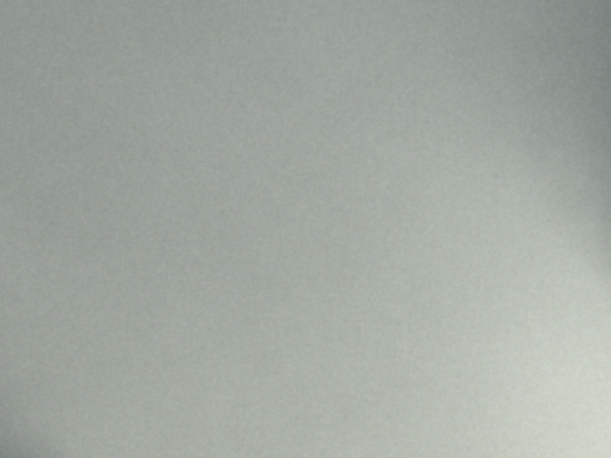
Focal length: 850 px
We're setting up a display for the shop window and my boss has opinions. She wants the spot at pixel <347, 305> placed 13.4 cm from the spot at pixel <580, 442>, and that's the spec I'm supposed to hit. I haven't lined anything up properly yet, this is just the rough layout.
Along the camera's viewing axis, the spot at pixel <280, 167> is 26.4 cm out.
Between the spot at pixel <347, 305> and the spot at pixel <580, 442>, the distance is 10.9 cm.
